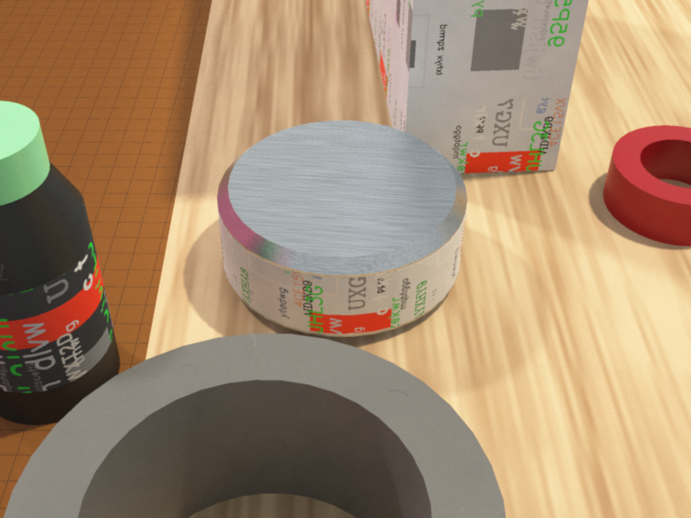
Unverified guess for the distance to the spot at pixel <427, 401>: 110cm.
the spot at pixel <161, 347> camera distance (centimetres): 29.6
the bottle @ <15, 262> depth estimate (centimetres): 23.2
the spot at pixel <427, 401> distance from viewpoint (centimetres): 21.8
